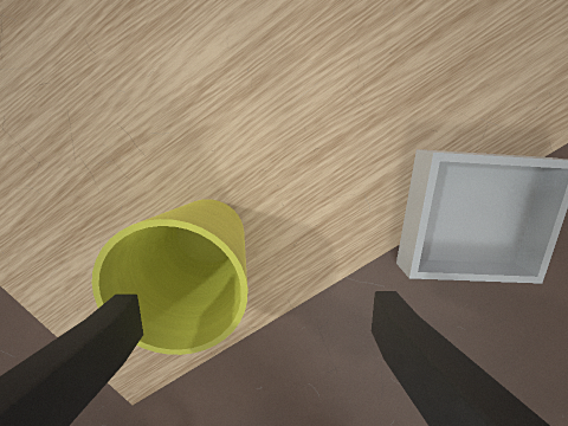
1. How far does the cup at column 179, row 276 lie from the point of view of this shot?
0.189 metres
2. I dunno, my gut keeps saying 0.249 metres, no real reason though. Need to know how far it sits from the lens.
0.189 metres
